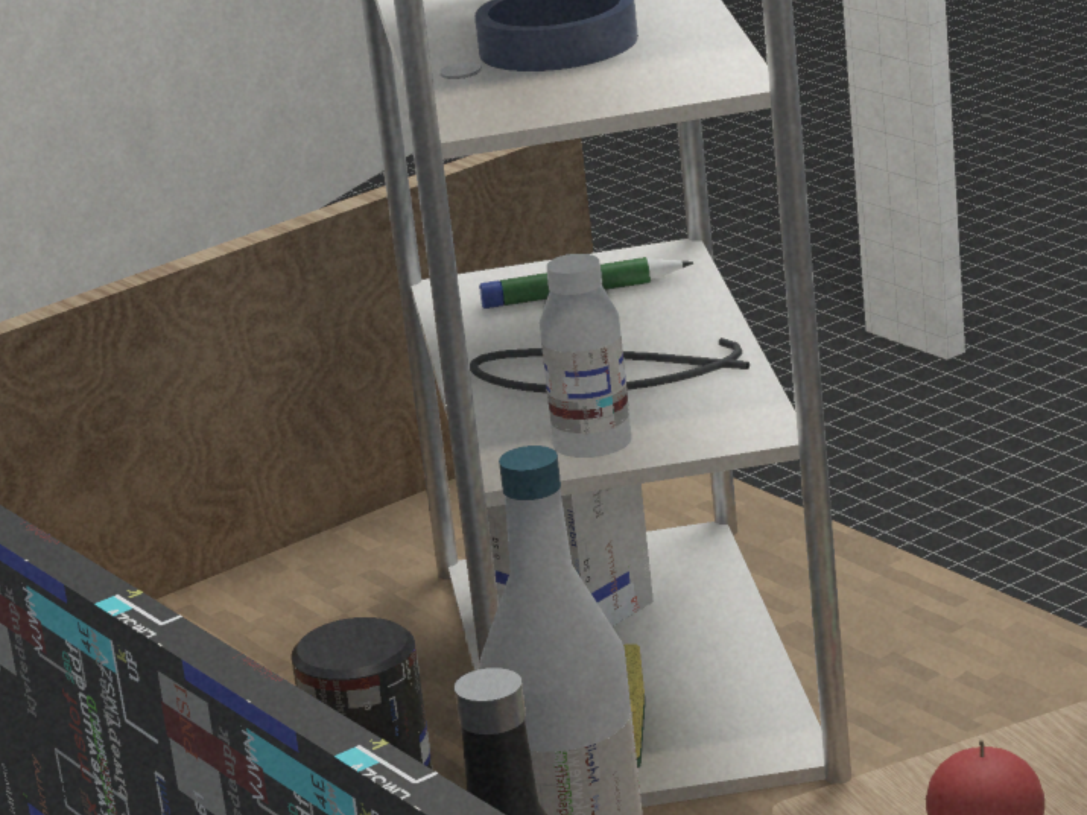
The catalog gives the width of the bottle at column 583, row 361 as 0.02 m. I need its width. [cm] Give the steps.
Actual size ~ 2.0 cm (your figure)
There's nothing to calculate: the width is 2.0 cm.
